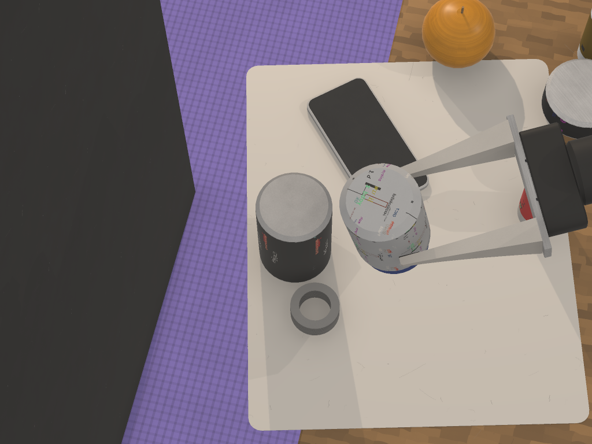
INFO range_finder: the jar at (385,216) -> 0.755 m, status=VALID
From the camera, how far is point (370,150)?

1.039 m

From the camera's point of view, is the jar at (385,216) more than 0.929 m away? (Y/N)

N

